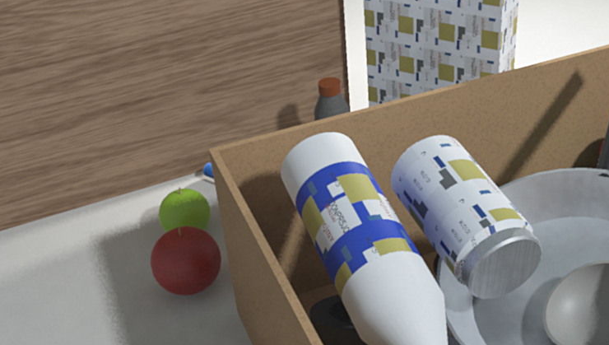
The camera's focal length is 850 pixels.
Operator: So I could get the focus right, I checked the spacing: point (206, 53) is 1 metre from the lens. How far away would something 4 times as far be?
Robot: 4 metres
